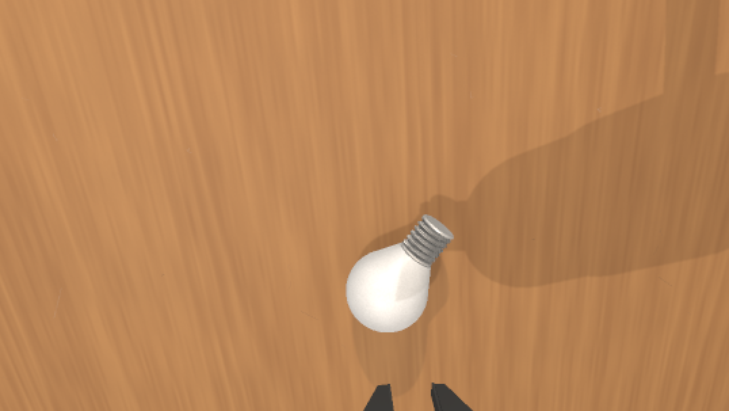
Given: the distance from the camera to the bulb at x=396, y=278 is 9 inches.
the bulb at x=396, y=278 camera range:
9 inches
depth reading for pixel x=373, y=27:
9 inches
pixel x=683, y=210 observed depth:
10 inches
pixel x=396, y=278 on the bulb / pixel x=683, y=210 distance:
6 inches
